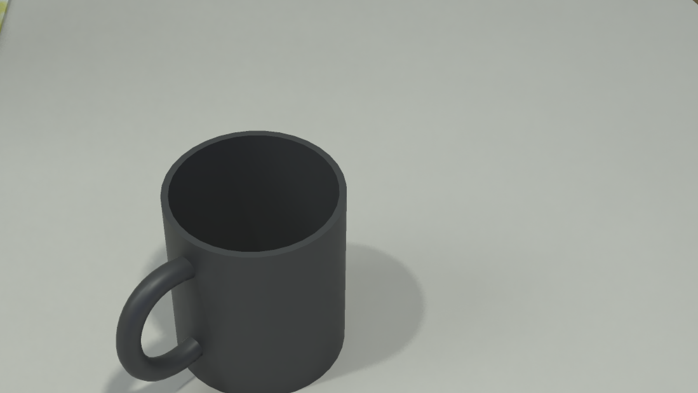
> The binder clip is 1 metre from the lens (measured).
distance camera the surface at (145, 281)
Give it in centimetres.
50.3cm
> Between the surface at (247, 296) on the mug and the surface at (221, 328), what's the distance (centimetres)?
2.4cm
